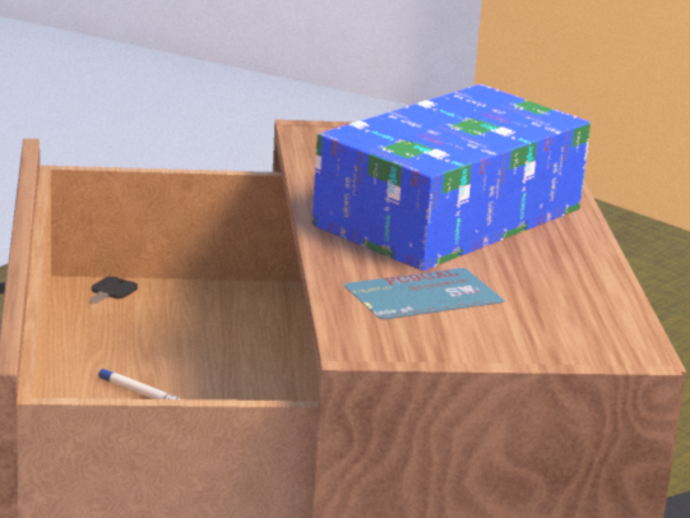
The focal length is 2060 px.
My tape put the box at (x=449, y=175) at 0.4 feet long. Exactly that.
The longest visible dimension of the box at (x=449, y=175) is 0.4 feet.
